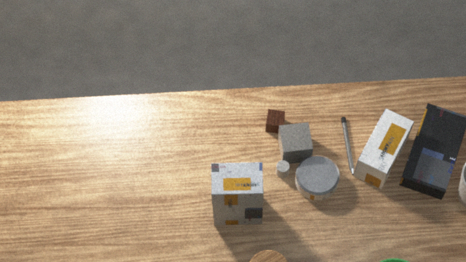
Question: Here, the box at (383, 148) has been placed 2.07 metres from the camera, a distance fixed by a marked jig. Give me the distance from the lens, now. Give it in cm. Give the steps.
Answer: Depth ≈ 207.0 cm (your figure)
So the depth is 207.0 cm.
